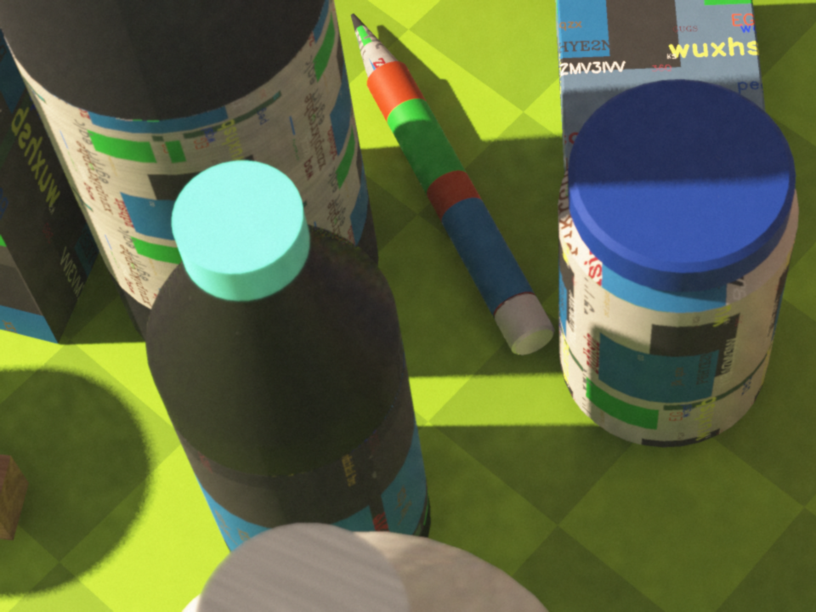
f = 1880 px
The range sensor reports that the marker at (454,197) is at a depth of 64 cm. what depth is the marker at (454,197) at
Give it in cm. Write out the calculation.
Depth: about 64.0 cm (as stated)
So the depth is 64.0 cm.
